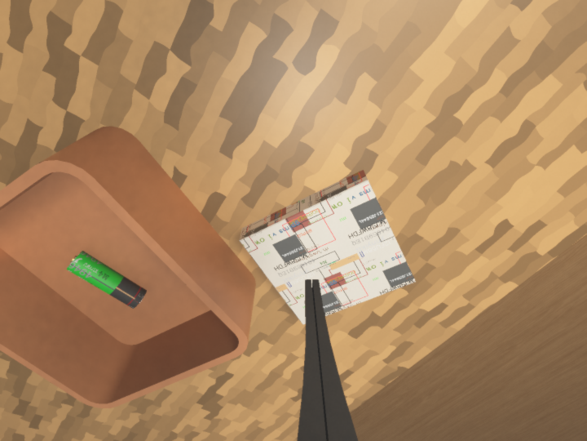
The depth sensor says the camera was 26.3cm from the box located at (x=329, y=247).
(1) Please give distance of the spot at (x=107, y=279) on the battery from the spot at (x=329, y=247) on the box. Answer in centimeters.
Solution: around 18.3cm
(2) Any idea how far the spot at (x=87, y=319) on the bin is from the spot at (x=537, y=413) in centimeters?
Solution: around 212.5cm
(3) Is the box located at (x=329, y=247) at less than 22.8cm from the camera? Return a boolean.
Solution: false
